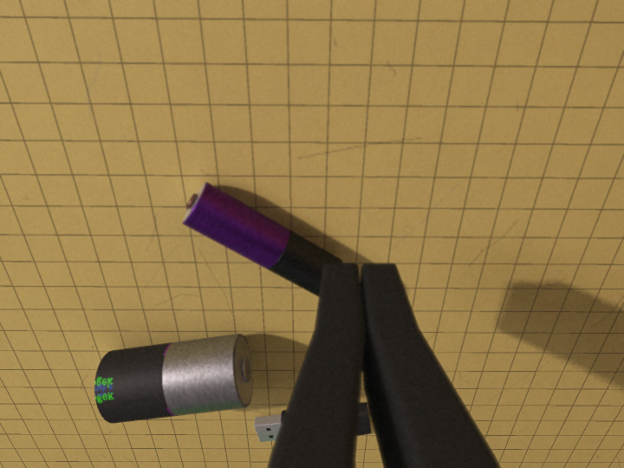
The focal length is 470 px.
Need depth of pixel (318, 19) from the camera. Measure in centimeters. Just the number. 11.8
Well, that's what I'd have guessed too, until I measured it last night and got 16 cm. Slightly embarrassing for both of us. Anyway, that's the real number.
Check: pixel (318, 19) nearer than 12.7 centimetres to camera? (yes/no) No.
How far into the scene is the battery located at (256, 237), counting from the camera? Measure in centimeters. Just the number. 18.8
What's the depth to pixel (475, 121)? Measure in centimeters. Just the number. 18
